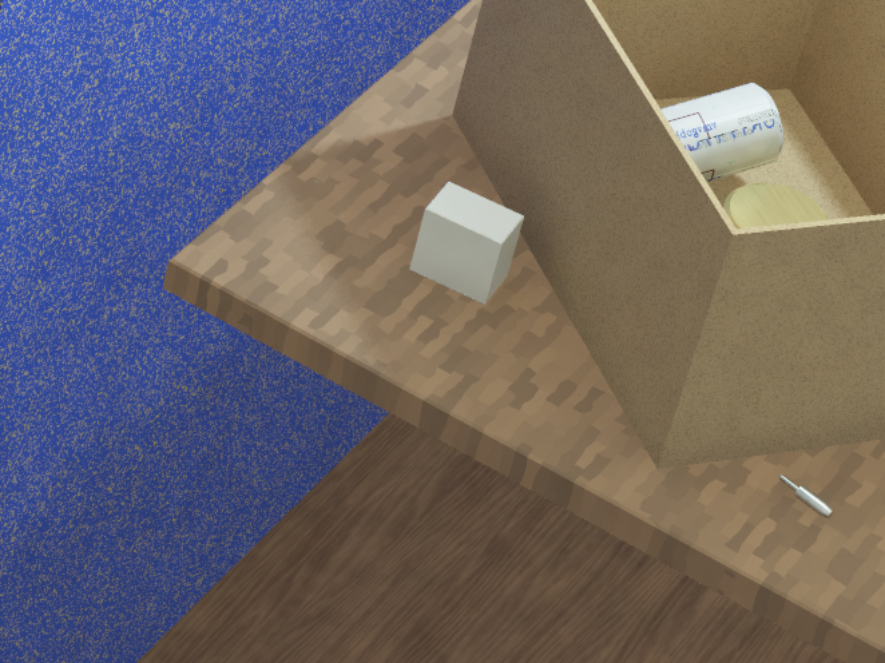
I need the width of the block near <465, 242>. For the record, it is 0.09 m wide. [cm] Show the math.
True size ≈ 9.0 cm (given)
No estimate is needed, so the answer is 9.0 cm.
